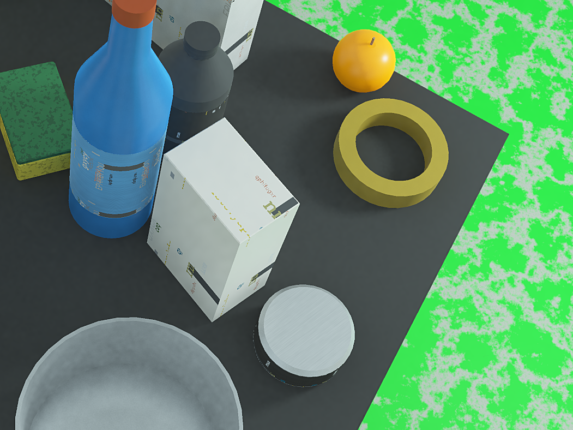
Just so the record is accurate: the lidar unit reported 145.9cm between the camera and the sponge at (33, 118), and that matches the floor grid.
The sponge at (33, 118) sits 145.9cm from the camera.
